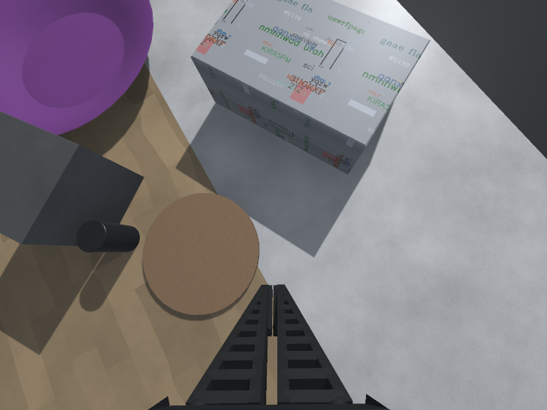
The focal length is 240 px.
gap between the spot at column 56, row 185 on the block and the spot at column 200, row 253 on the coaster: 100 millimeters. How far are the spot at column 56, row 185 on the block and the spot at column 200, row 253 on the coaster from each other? 100 millimeters
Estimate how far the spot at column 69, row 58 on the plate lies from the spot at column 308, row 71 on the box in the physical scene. 249 millimeters
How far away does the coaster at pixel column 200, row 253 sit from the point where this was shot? 192 millimeters
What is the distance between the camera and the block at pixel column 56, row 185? 146 millimeters
